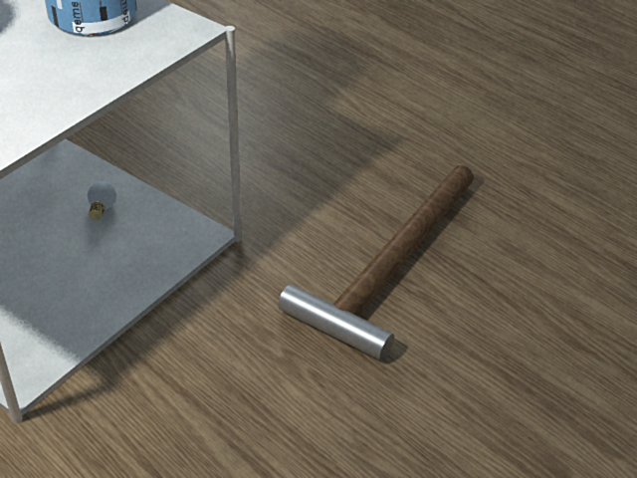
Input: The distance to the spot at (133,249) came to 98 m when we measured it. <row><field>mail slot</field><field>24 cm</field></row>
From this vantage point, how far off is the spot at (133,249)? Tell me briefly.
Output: About 98 cm, going by the photo. Is 98 m a typo?
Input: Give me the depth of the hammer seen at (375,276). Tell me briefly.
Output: Somewhere near 94 cm.
